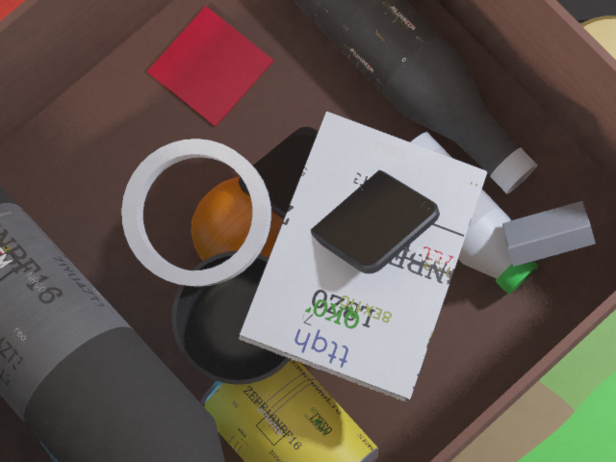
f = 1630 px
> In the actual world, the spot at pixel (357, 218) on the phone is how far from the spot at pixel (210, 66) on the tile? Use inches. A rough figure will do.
My estimate is 8 inches.
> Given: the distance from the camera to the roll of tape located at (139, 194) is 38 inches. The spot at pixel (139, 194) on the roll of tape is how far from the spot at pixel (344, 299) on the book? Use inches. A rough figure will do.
Straight line: 5 inches.
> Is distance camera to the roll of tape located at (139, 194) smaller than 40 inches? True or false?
true
